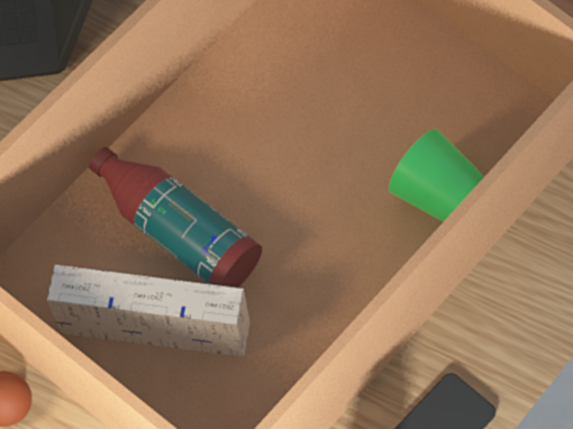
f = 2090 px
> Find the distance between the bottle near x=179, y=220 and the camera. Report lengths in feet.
around 7.1 feet
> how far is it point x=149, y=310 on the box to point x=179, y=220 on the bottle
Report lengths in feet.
around 0.4 feet
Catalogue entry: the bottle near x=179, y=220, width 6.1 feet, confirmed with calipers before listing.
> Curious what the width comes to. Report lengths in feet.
It looks closer to 0.2 feet, so I'd double-check that 6.1 feet.
